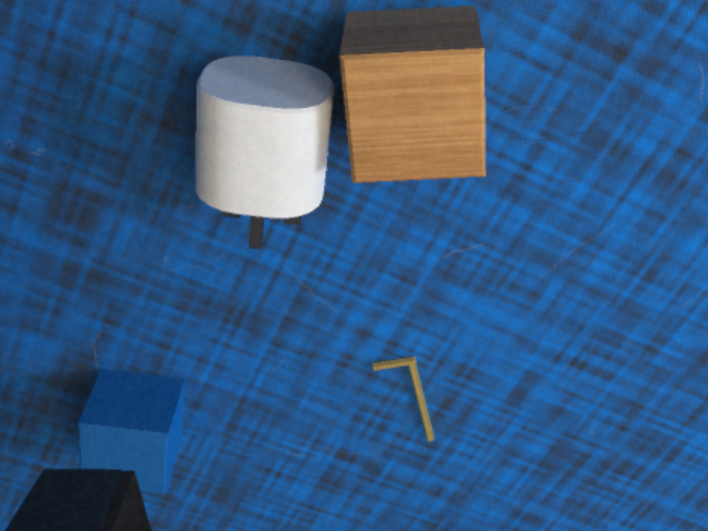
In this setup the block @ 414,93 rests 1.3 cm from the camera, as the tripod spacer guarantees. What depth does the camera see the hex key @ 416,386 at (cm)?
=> 38.9 cm
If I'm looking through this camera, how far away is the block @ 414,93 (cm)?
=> Roughly 27.2 cm. The 1.3 cm figure must have the wrong number or unit.
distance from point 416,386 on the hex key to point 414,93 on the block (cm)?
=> 15.6 cm
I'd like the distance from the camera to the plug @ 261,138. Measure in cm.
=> 28.4 cm
